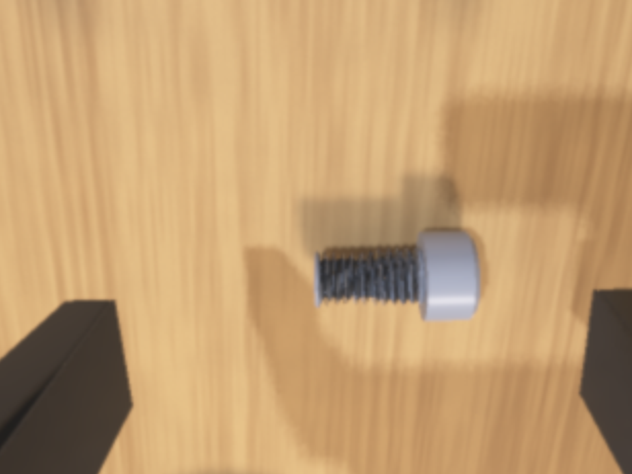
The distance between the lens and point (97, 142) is 6.7 in.
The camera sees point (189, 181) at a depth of 6.8 in.
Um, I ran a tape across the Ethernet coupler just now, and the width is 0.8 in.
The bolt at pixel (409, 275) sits 6.4 in from the camera.
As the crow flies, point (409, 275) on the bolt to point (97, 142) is 3.6 in.
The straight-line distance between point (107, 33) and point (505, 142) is 4.3 in.
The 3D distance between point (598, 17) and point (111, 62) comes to 5 in.
